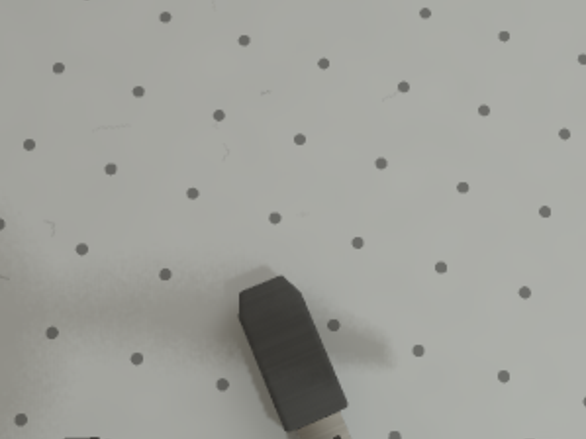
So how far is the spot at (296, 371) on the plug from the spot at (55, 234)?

7.4 centimetres.

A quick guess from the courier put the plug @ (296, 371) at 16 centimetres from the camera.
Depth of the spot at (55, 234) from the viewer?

16.3 centimetres.

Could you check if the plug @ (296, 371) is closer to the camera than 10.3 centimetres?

Nope.

